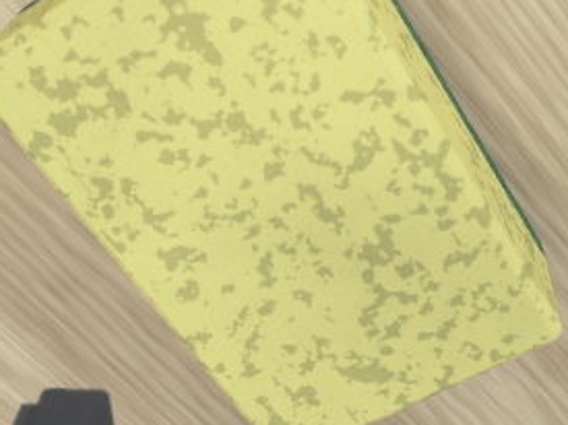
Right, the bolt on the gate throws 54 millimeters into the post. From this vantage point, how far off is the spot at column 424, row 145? The z-distance from the camera to the spot at column 424, row 145 is 187 millimeters.
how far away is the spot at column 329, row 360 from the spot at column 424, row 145 Measured point to point, the spot at column 424, row 145 and the spot at column 329, row 360 are 50 millimeters apart.
